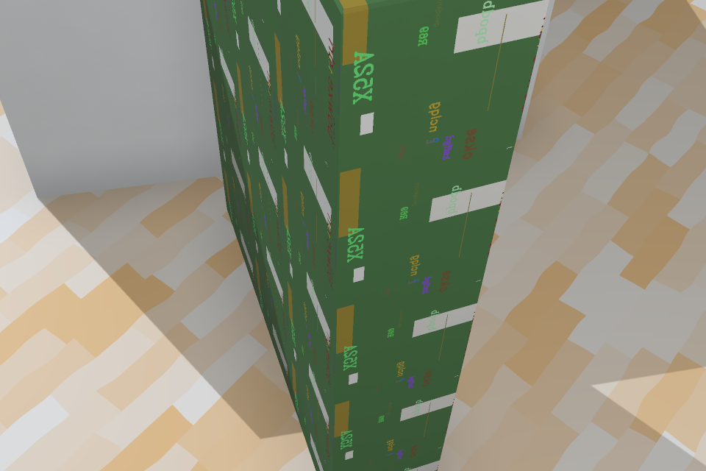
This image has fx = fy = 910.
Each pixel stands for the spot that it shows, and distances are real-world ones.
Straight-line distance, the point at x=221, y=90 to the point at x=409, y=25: 231 mm.
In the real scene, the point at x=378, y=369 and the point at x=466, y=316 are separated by 37 mm, point to point.
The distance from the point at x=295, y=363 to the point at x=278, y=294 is 32 mm.
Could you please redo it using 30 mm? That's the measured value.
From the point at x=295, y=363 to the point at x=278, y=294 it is 30 mm.
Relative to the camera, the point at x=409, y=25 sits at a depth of 191 mm.
